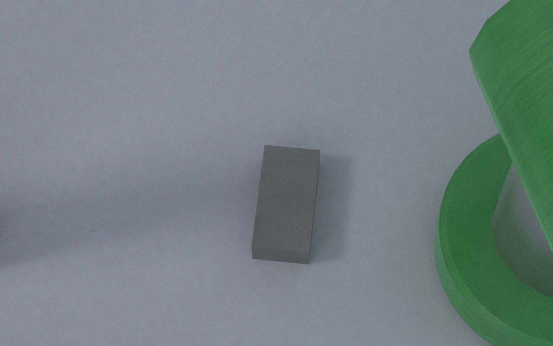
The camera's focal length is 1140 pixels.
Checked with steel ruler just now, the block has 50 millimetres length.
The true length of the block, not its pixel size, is 50 millimetres.
